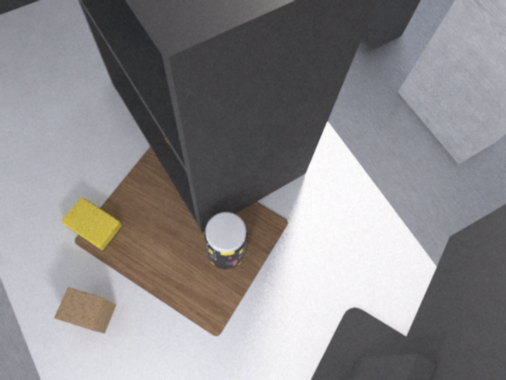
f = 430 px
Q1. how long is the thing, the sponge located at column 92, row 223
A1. Around 10.1 centimeters.

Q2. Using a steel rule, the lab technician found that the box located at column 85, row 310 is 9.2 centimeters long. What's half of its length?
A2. 4.6 centimeters.

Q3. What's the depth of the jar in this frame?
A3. Around 71.4 centimeters.

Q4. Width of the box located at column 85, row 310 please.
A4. Around 5.3 centimeters.

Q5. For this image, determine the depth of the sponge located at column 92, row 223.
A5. Around 82.5 centimeters.

